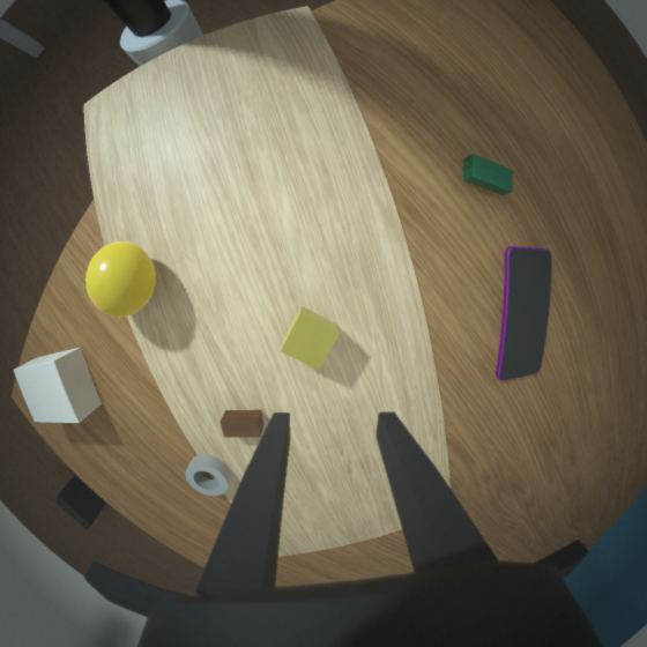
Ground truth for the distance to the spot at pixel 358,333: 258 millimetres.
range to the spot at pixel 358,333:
258 millimetres
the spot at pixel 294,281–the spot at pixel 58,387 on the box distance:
283 millimetres
